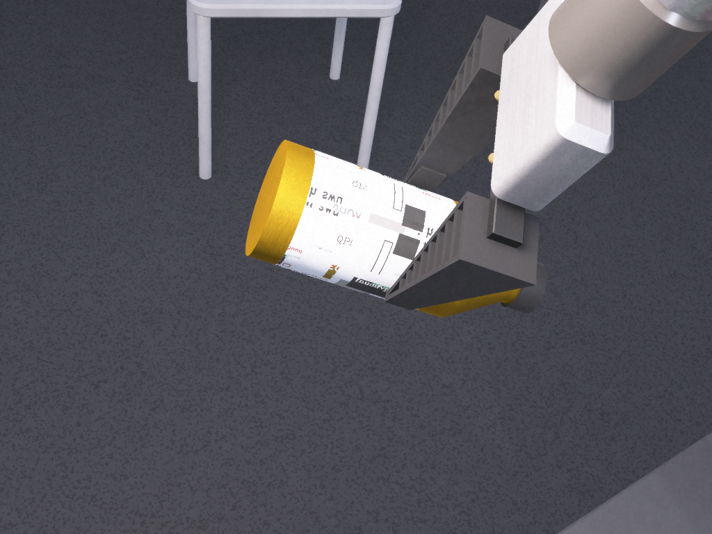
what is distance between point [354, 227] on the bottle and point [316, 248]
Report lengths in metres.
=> 0.022 m
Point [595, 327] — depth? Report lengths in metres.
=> 1.844 m
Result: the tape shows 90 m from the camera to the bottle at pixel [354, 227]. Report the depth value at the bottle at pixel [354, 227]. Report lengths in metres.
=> That 90 m doesn't fit this picture. I'd estimate 0.425 m.
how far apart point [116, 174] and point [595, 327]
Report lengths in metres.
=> 1.135 m
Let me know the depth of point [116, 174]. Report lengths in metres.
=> 1.981 m
